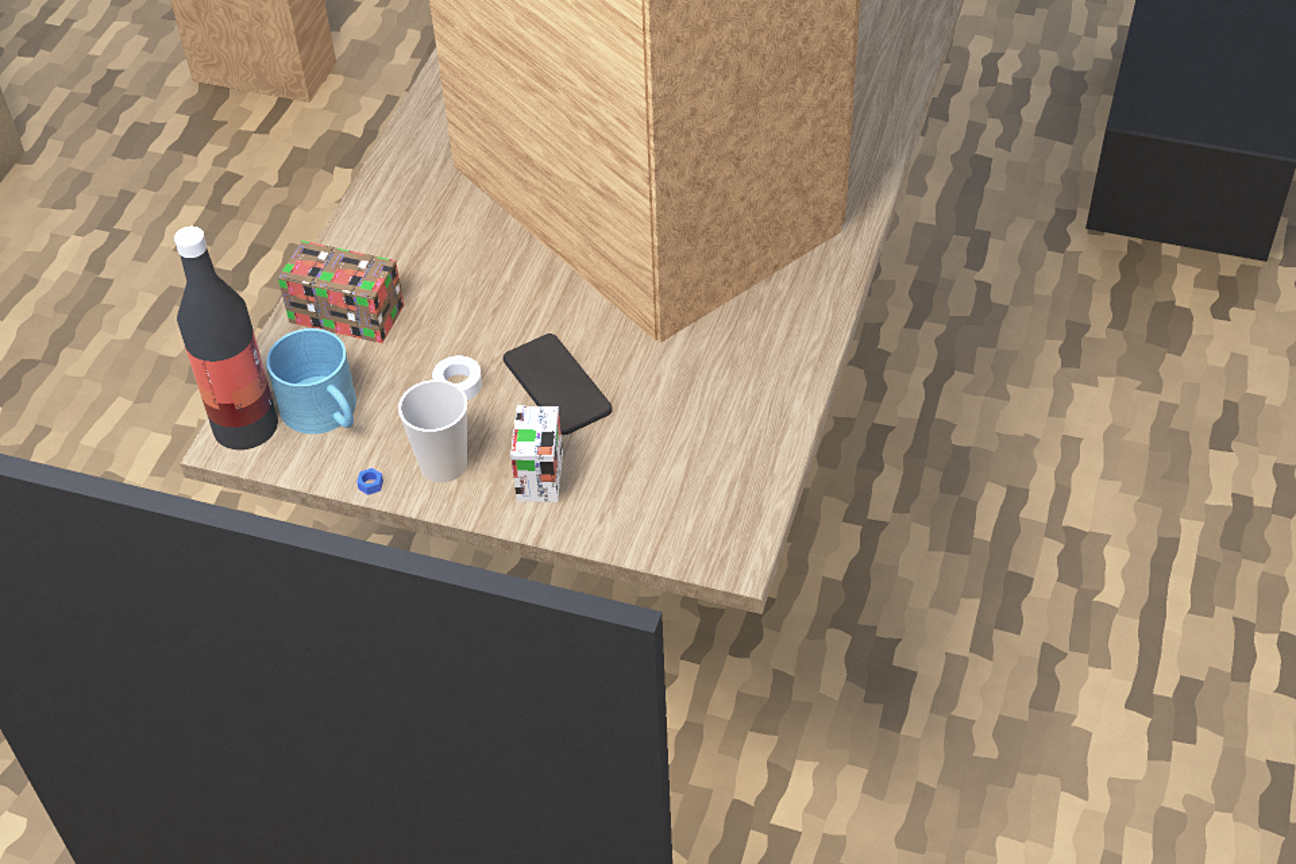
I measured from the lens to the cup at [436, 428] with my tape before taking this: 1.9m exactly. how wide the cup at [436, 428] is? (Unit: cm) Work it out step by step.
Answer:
Distance ≈ 190.0 cm, as given
Edges: (407, 431), (466, 431)
Size in the image = 466 − 407 = 59 px
Focal length ≈ 1850 px
Physical size = distance × size in the image / focal length = 190.0 × 59 / 1850 = 6.1 cm
